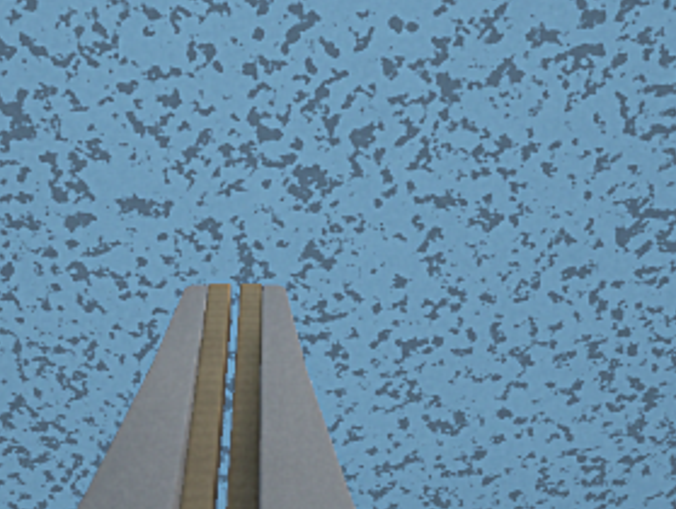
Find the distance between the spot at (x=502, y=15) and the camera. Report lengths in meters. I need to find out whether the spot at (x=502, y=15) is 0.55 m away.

0.187

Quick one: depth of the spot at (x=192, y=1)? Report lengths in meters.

0.179

